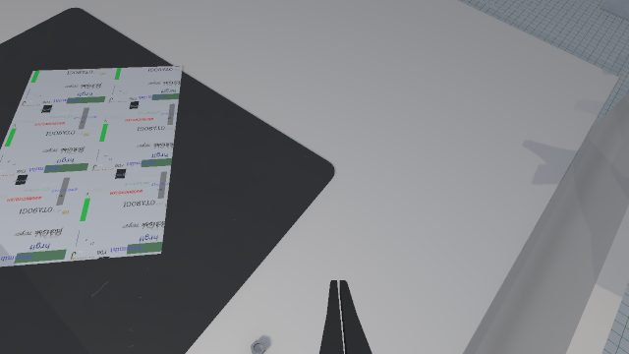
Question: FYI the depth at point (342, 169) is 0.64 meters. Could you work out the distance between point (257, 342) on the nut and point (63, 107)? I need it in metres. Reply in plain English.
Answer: It comes to 0.55 meters.

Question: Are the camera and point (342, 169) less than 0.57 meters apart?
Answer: No

